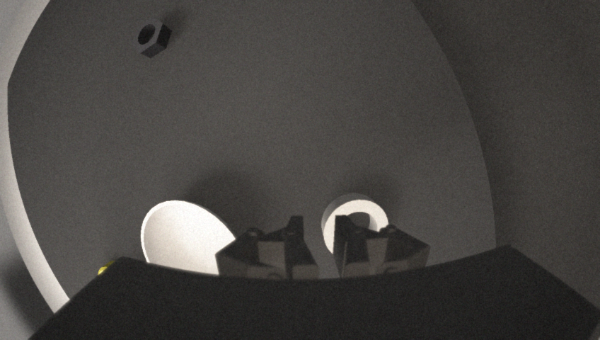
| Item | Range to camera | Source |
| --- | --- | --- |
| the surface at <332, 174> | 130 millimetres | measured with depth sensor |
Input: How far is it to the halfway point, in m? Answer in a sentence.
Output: Going by the figure you gave, it's 0.065 metres.
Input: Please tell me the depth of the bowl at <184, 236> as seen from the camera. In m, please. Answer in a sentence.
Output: It's 0.134 metres away.
